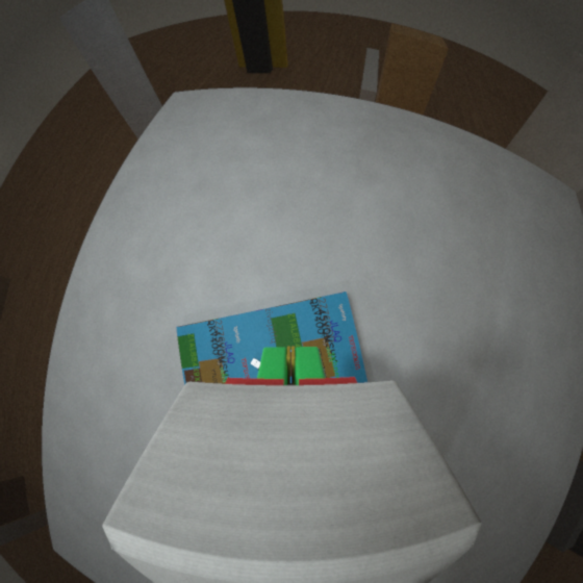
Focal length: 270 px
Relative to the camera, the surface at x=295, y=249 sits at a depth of 0.393 m.
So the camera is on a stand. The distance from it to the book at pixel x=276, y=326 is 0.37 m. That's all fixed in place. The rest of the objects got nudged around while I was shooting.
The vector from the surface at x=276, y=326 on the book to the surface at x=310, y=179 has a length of 0.269 m.
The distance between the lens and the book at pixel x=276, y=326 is 0.37 m.
